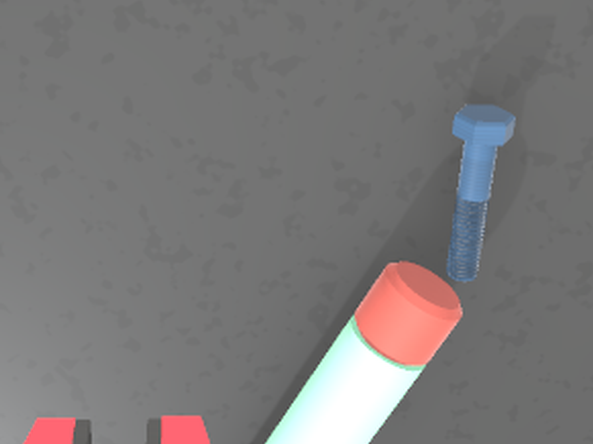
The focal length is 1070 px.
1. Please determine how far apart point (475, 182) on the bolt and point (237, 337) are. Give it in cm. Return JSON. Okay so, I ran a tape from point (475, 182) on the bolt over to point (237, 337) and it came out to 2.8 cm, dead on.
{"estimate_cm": 2.8}
